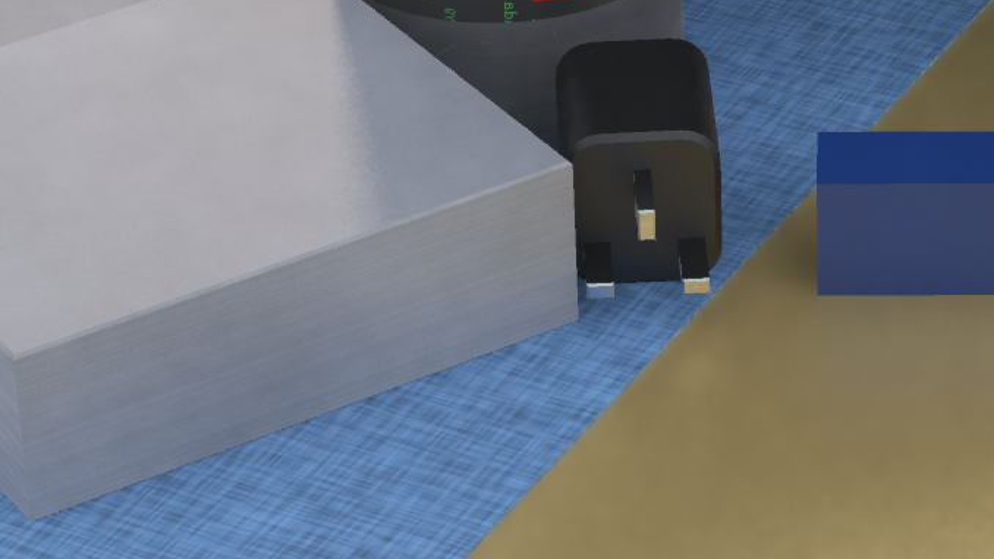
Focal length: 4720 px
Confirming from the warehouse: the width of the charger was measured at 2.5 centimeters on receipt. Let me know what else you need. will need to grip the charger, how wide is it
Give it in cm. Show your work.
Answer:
Real size ≈ 2.5 cm (as stated)
No estimate is needed, so the answer is 2.5 cm.
